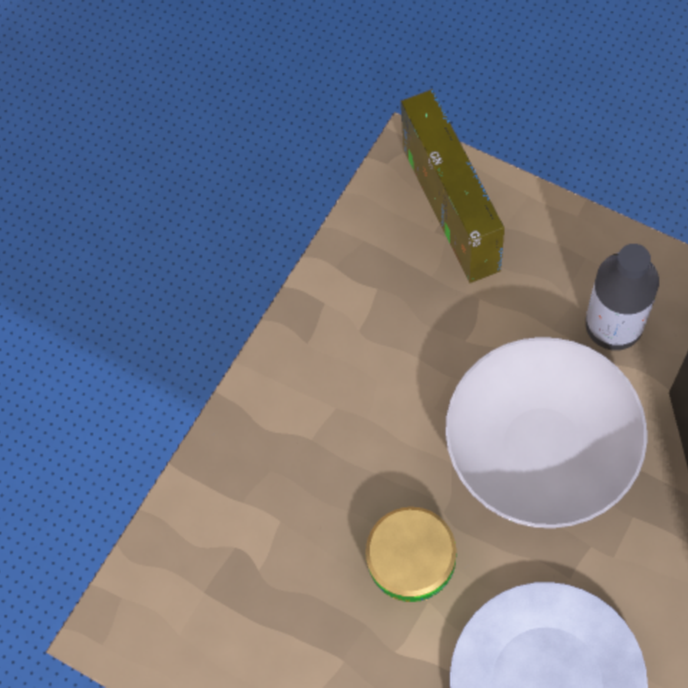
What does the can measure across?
8.3 centimetres

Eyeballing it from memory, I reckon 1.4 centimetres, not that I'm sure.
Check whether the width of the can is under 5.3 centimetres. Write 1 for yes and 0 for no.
0

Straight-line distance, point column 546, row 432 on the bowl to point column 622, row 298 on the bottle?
15.9 centimetres

